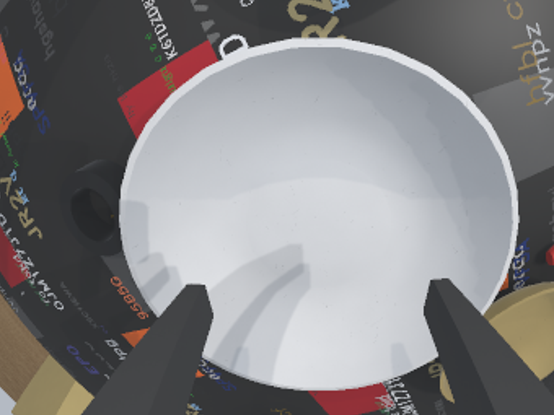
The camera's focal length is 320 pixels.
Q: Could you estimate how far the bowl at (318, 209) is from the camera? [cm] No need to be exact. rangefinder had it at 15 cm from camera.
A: It's 15 cm away.
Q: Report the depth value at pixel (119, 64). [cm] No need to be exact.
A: Depth: 14 cm.
